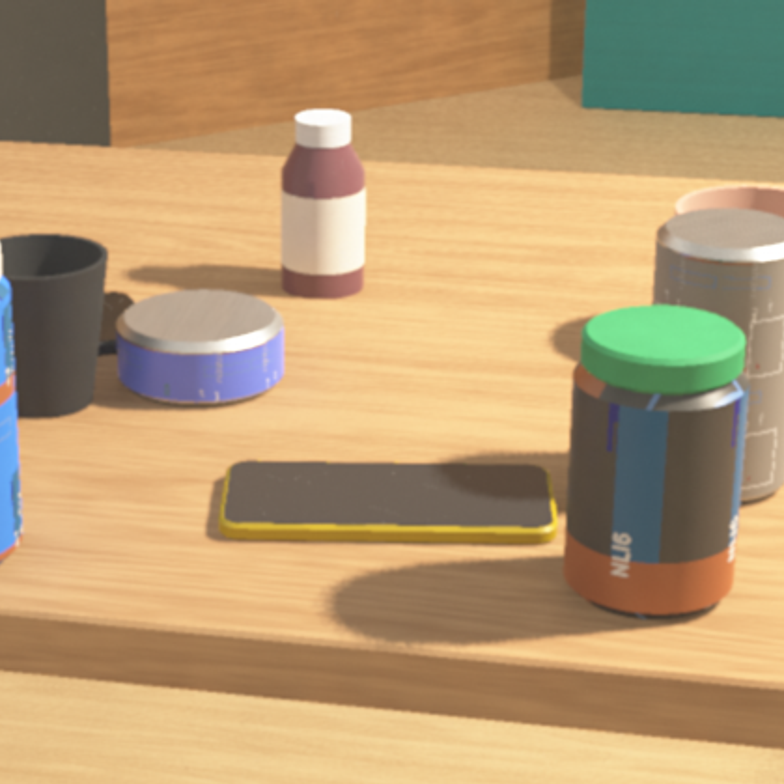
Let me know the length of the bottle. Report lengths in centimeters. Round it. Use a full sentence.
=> The overall length of the bottle works out to 10 centimeters.
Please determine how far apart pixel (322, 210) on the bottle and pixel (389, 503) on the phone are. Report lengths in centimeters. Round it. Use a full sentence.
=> As the crow flies, pixel (322, 210) on the bottle to pixel (389, 503) on the phone is 29 centimeters.
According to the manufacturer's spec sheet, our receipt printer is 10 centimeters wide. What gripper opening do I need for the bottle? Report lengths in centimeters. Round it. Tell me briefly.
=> In reality, the bottle is 5 centimeters wide.
